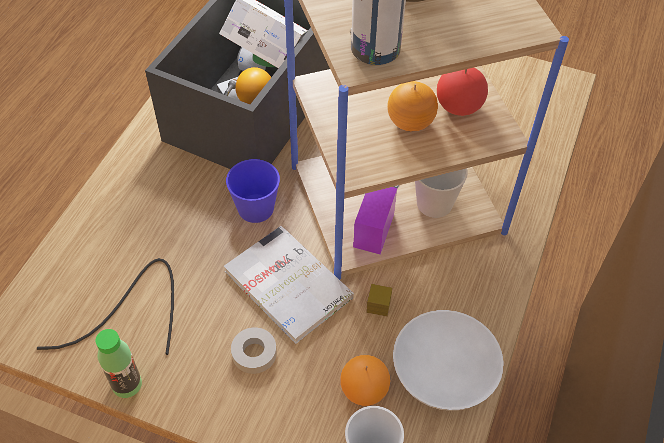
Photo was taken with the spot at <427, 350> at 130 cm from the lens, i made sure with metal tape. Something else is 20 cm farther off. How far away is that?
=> 150 cm
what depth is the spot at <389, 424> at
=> 115.1 cm
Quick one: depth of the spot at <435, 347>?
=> 130.3 cm
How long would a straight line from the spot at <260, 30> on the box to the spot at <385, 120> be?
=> 32.9 cm
